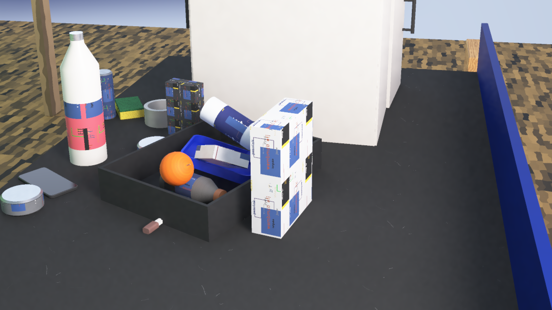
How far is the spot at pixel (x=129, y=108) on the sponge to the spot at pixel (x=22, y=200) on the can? roughly 57 centimeters
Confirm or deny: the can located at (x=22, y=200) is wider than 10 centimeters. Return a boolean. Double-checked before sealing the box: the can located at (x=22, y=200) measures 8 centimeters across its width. false
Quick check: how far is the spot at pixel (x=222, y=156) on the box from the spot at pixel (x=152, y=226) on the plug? roughly 20 centimeters
